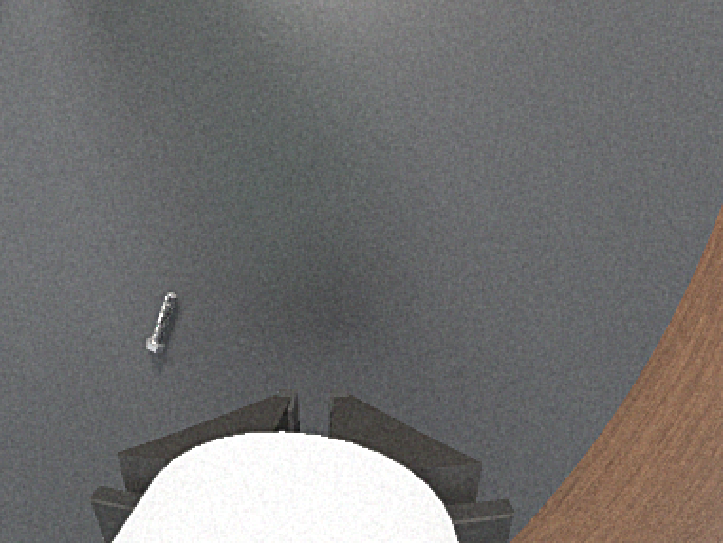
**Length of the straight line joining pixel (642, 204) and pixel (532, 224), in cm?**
6.7

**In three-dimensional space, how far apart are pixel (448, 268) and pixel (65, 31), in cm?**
21.8

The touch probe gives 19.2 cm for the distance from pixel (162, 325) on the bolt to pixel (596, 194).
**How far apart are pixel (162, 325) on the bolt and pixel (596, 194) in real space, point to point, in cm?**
19.2

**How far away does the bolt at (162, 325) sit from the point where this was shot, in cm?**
15.7

